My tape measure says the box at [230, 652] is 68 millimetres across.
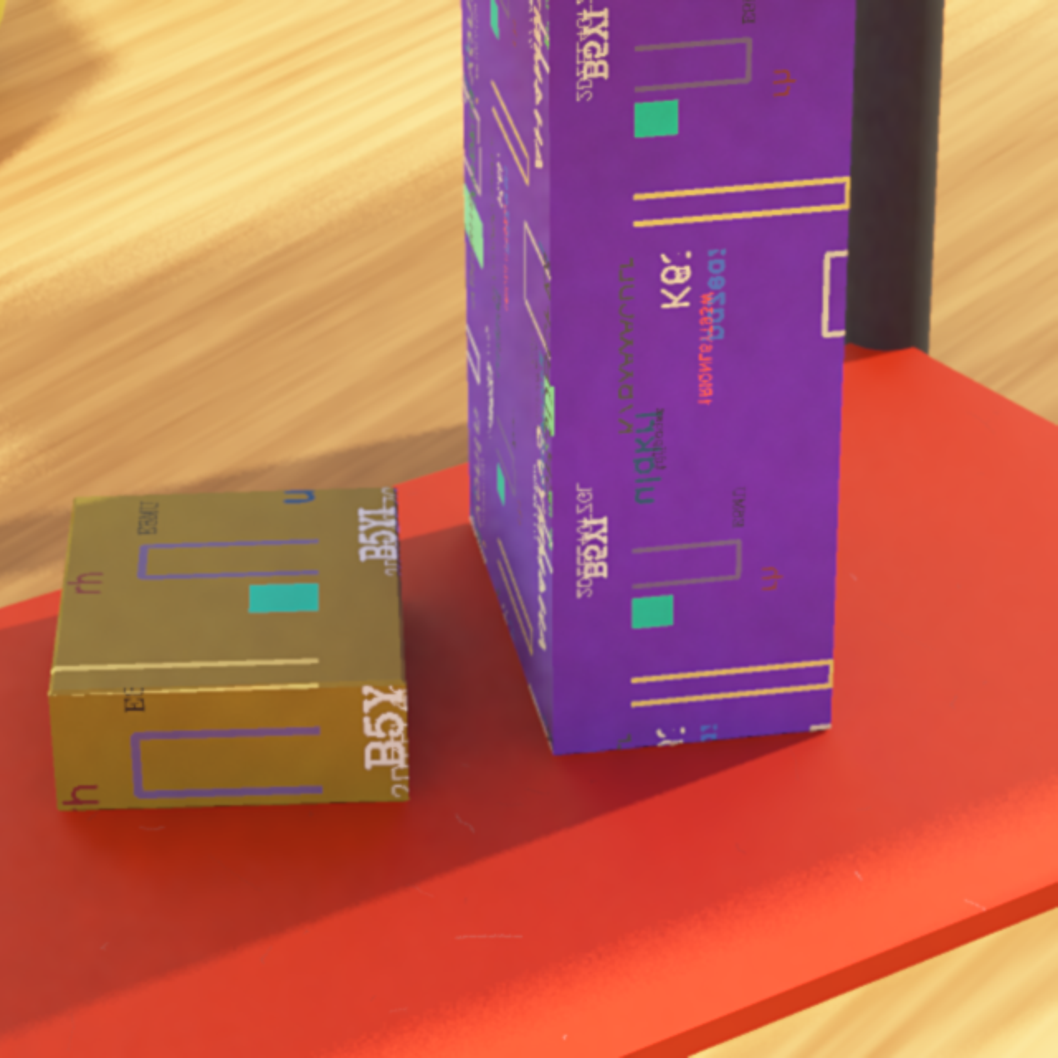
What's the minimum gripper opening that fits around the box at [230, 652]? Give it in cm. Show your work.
Actual size = 6.8 cm (given)
There's nothing to calculate: the width is 6.8 cm.
